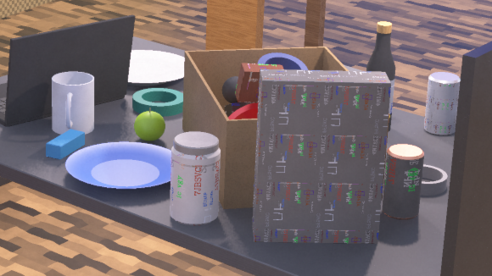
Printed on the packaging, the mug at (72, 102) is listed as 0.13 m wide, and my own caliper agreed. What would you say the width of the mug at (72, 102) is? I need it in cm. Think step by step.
Real span = 13.0 cm, as given
There's nothing to calculate: the width is 13.0 cm.
